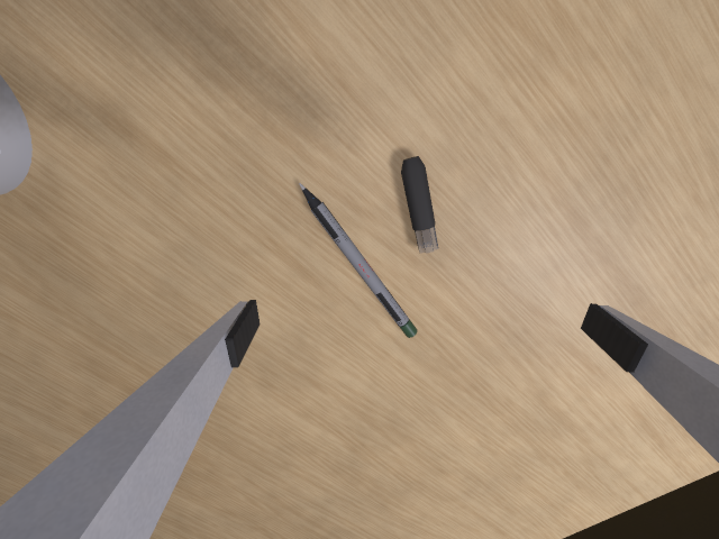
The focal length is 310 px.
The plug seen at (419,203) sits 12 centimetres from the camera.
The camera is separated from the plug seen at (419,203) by 12 centimetres.
